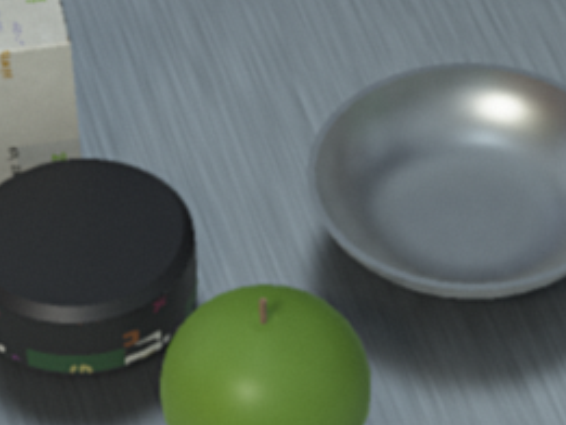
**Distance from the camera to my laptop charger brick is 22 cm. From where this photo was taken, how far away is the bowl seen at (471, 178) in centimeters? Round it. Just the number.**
115

